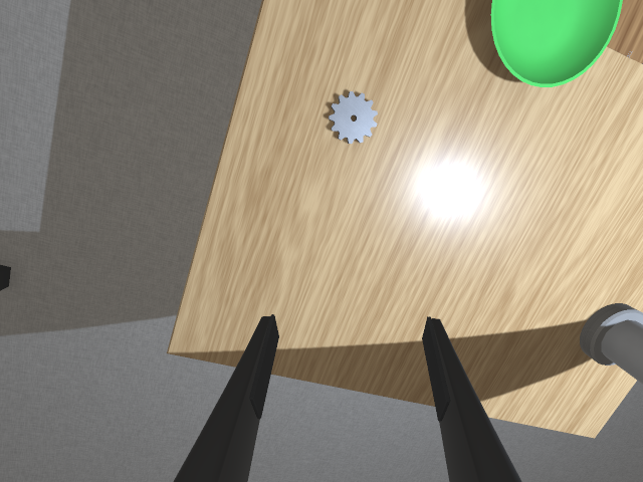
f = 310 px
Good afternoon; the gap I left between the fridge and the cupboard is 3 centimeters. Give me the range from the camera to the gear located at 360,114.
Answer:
29.7 centimeters
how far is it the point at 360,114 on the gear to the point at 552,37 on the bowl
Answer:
20.3 centimeters
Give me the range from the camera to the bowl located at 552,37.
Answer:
28.6 centimeters
